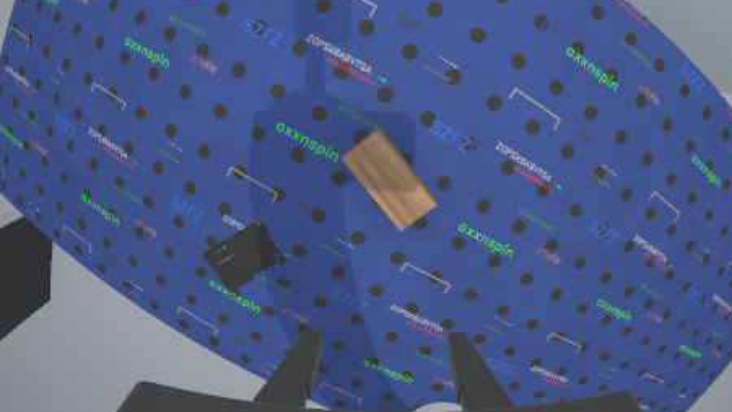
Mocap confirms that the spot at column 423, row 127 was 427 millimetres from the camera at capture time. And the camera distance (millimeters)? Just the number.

427

